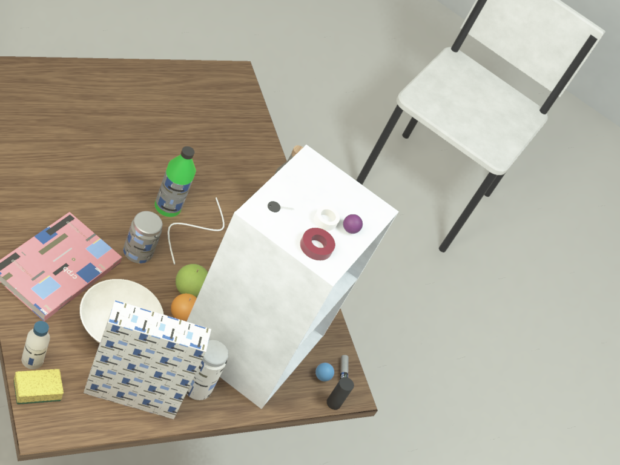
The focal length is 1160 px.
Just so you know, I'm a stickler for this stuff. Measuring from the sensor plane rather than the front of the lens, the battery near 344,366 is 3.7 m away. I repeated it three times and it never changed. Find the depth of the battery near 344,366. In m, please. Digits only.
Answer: 3.7
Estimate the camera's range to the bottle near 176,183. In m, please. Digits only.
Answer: 3.75
